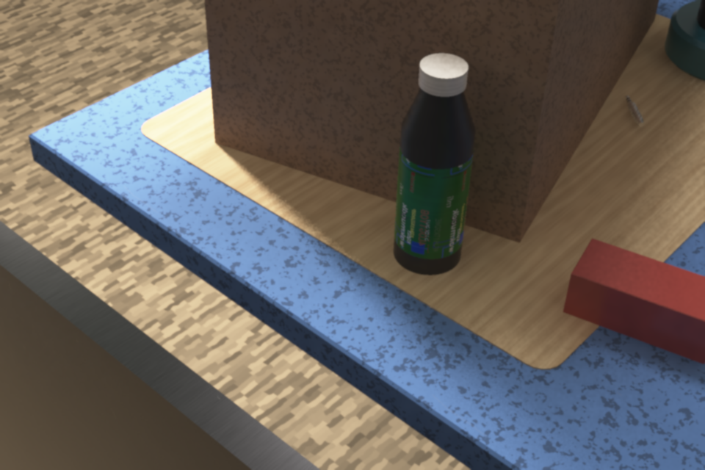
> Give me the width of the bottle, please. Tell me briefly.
I'd say 47 mm.
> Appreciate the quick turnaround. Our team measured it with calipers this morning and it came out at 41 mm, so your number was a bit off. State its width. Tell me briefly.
I'll go with the given 41 mm.
